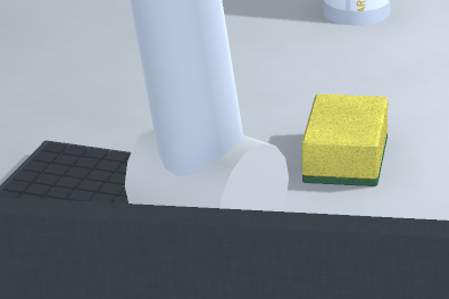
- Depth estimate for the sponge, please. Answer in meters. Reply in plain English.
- Around 1.81 m.
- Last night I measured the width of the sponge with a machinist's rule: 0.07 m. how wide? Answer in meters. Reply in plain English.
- You said it's 0.07 m.
